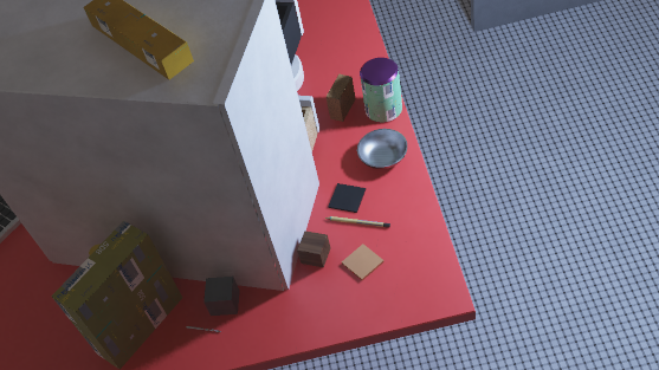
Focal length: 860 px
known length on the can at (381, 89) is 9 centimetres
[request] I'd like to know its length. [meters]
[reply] 0.09 m
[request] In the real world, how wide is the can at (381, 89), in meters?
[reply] ~0.05 m
